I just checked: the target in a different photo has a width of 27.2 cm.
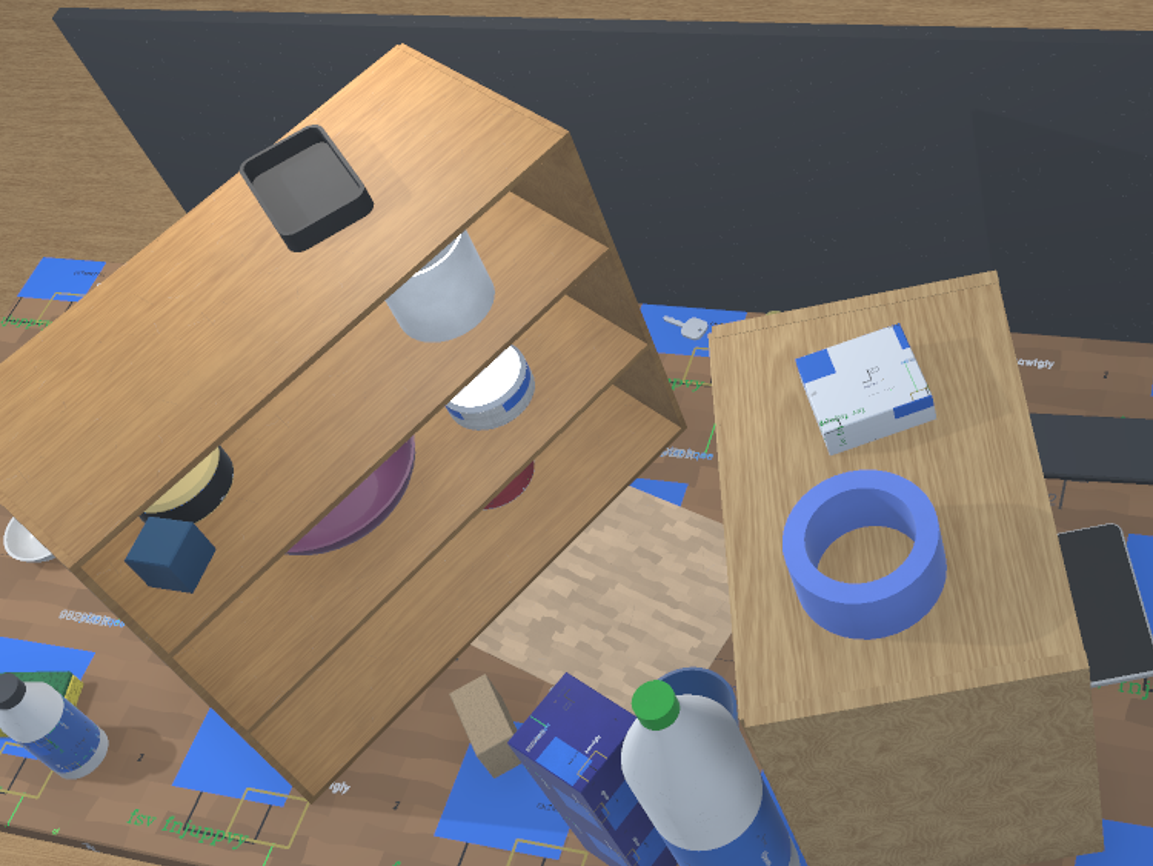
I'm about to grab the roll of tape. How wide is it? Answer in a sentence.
The span of the roll of tape from edge to edge is 10.3 cm.
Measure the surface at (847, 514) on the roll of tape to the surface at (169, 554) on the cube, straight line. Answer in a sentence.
A string stretched from the surface at (847, 514) on the roll of tape to the surface at (169, 554) on the cube would measure 53.2 cm.
